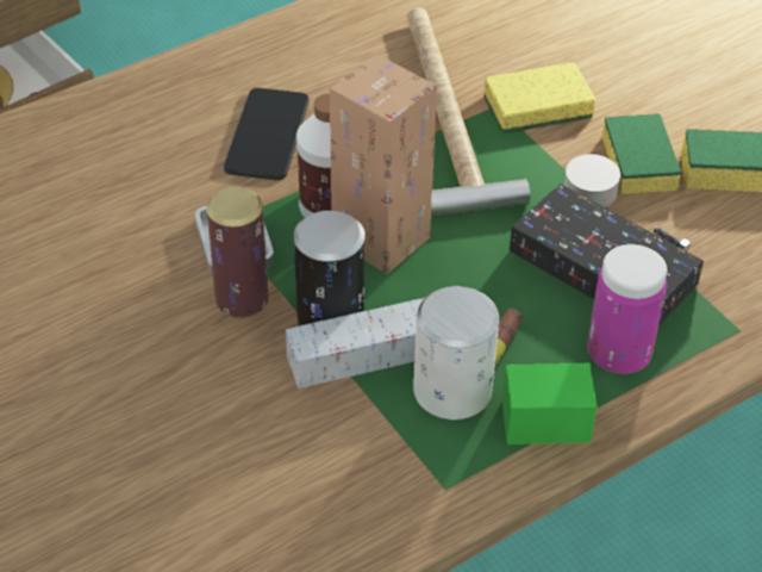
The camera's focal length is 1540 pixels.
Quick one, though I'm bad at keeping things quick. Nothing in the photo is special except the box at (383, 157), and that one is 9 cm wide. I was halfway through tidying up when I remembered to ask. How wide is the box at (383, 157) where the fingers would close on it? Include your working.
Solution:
True span ≈ 9.0 cm (your figure)
So the width is 9.0 cm.
